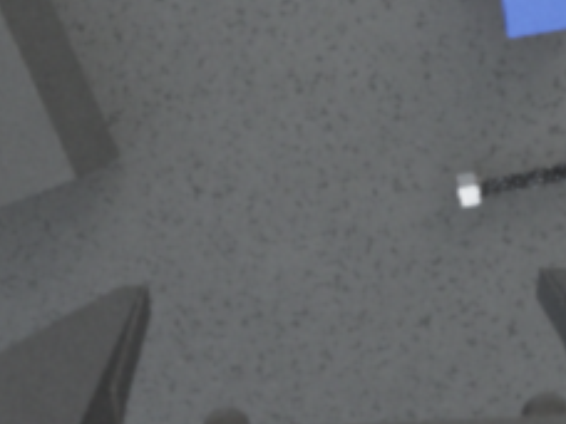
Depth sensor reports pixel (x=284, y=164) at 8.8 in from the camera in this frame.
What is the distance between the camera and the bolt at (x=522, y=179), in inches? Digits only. 7.9
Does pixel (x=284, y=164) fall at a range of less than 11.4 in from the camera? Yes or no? Yes.
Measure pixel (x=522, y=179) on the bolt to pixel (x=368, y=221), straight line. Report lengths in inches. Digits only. 1.9
